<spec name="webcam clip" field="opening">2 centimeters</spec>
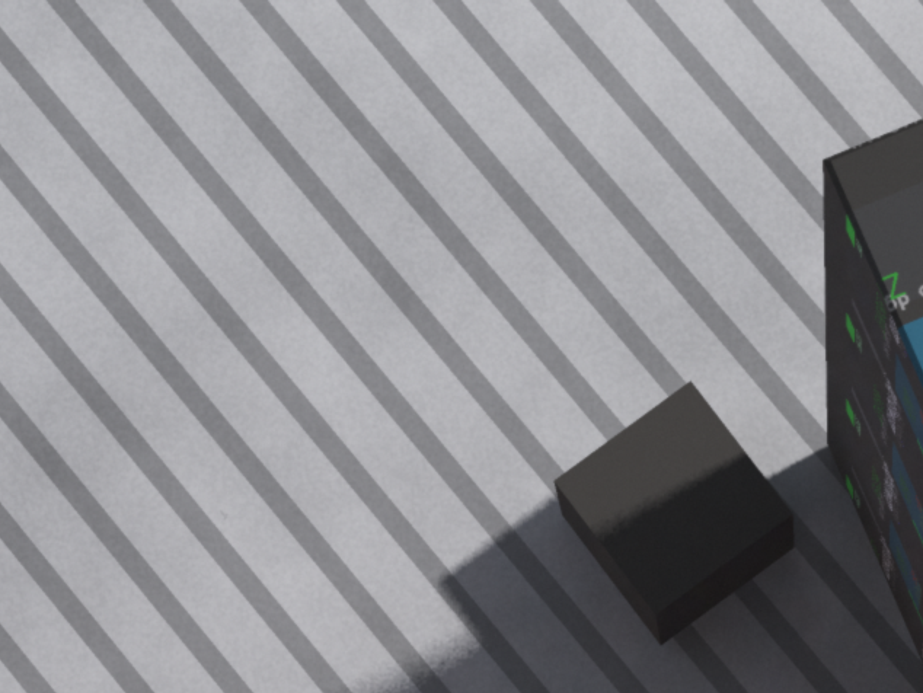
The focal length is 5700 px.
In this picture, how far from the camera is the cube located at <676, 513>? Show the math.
Real size ≈ 2.8 cm
Edges: (603, 567), (748, 458)
Size in the image = √((748 − 603)² + (567 − 458)²) = 181 px
Distance = focal length × real size / size in the image = 5700 × 2.8 / 181 = 88.2 cm
